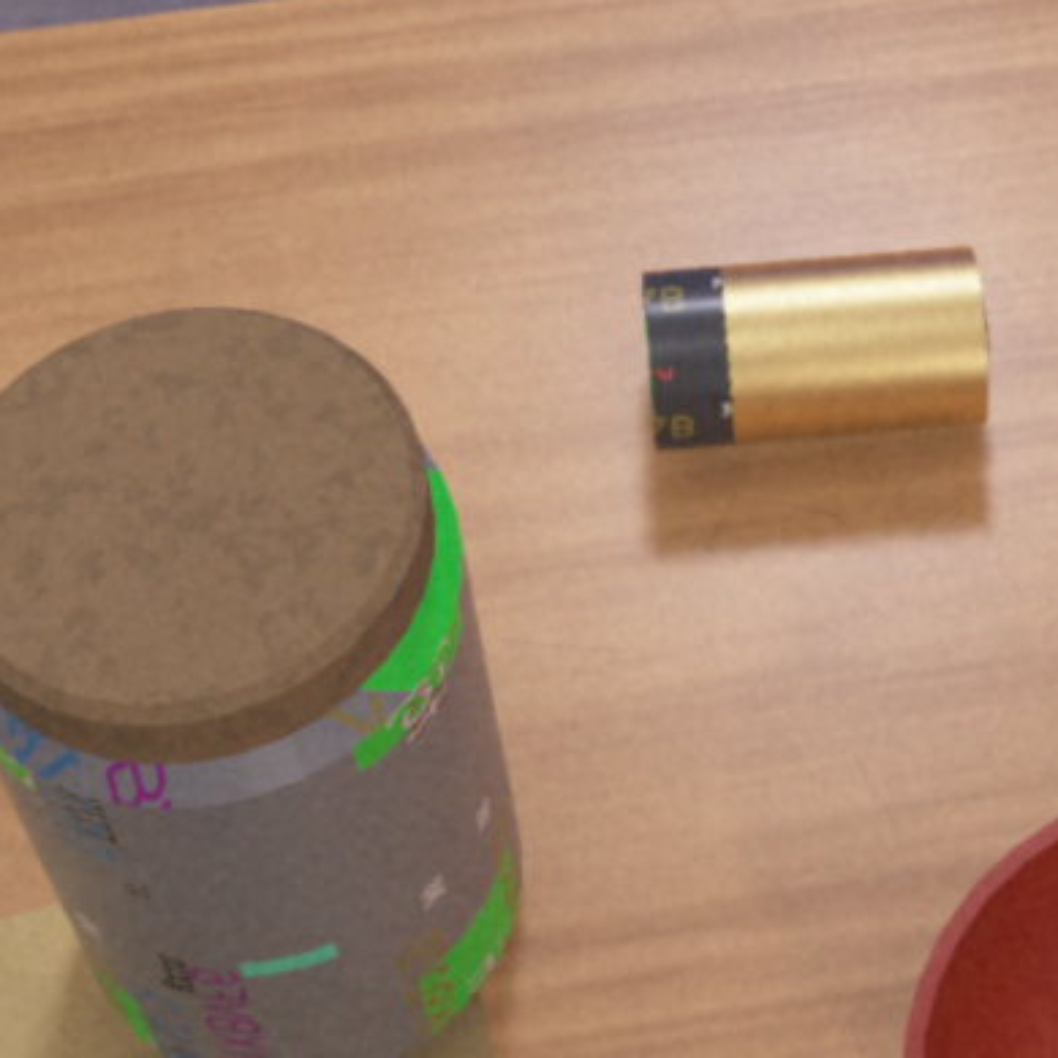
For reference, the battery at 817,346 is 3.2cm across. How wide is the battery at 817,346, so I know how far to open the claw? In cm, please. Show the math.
Actual size ~ 3.2 cm (given)
No estimate is needed, so the answer is 3.2 cm.
